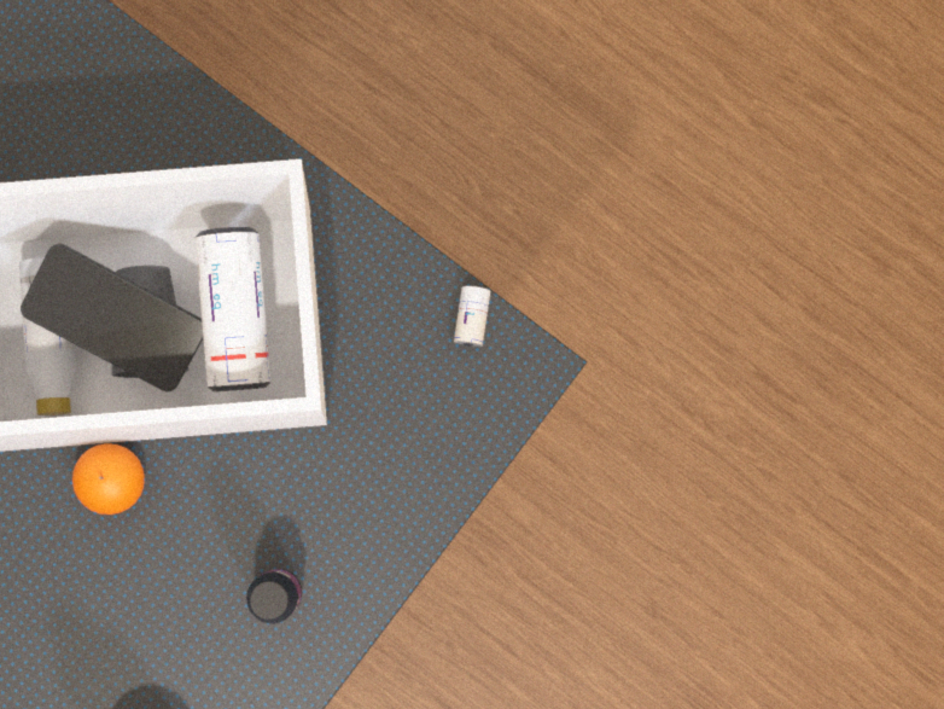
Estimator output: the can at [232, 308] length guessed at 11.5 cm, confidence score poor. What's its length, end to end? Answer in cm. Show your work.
Distance from the camera ~ 112.8 cm
Edges: (226, 227), (239, 389)
Apparent size = sqrt((239 - 226)**2 + (389 - 227)**2) = 163 px
Focal length ~ 1370 px
Real size = distance from the camera * apparent size / focal length = 112.8 * 163 / 1370 = 13.4 cm
